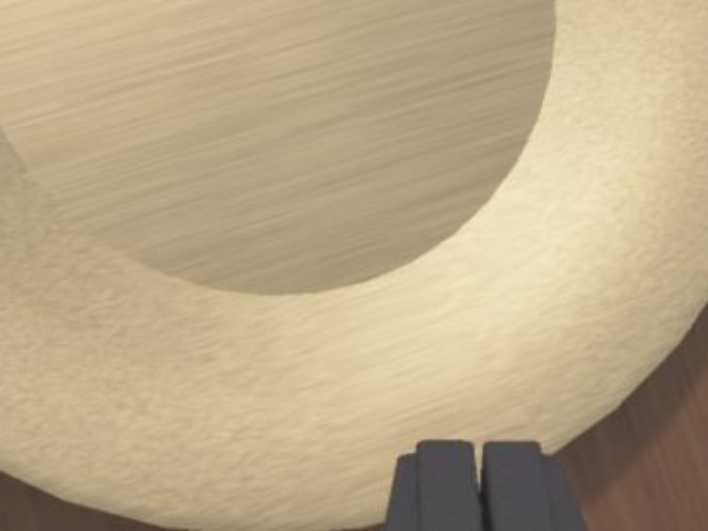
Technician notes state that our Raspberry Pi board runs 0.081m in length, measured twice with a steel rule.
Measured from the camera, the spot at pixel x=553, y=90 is 0.259m away.
